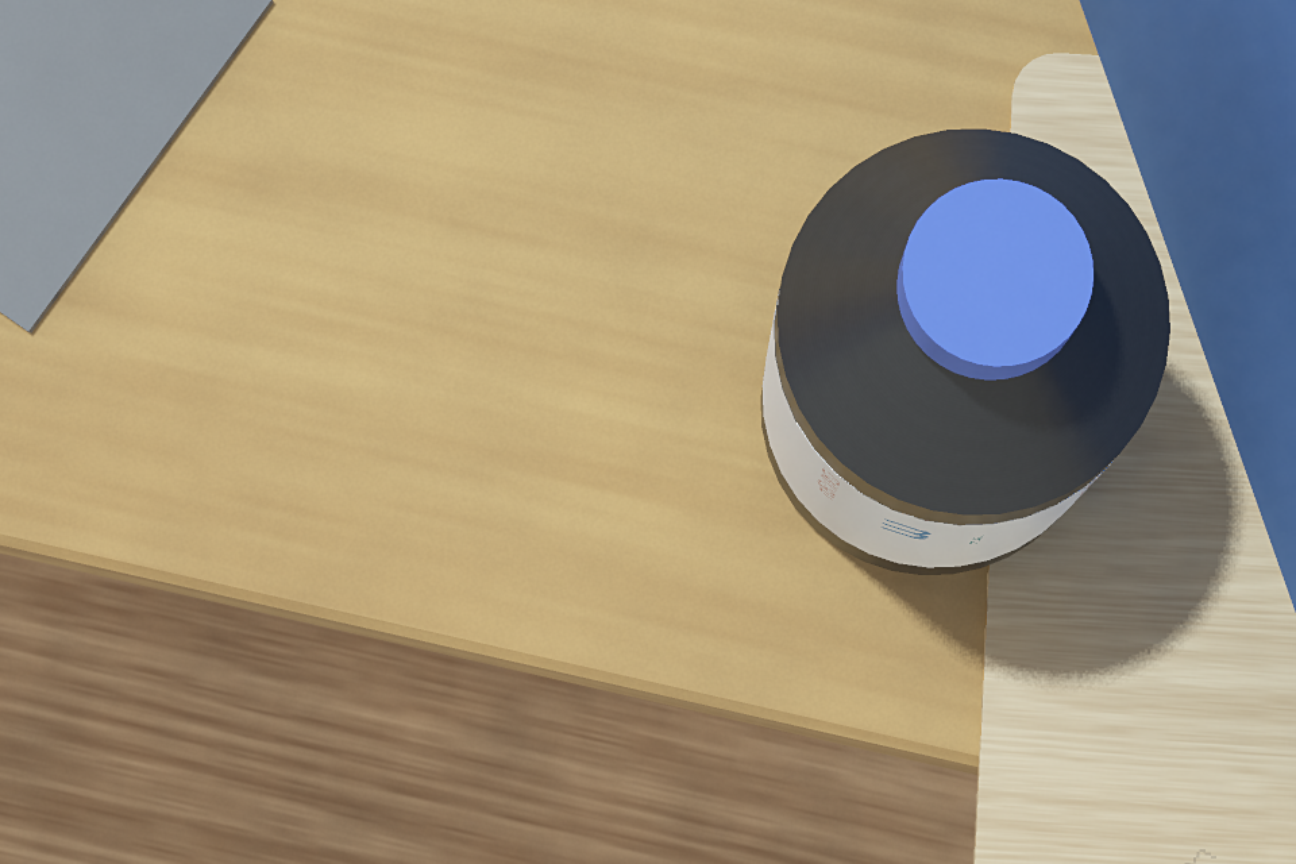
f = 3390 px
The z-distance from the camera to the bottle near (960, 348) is 0.531m.
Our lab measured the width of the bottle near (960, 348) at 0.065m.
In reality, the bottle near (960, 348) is 0.065m wide.
